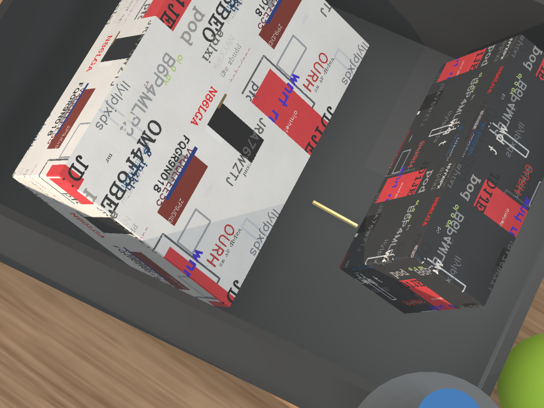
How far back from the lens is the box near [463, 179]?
Around 869 millimeters
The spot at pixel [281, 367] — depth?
Around 854 millimeters
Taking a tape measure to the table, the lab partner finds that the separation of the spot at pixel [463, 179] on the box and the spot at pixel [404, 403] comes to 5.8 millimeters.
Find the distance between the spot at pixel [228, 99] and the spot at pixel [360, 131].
Around 139 millimeters
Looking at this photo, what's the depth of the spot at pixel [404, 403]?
Around 653 millimeters
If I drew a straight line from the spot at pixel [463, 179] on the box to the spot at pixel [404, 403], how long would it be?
It looks closer to 251 millimeters, so I'd double-check that 5.8 millimeters.
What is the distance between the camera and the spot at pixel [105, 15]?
Around 1039 millimeters
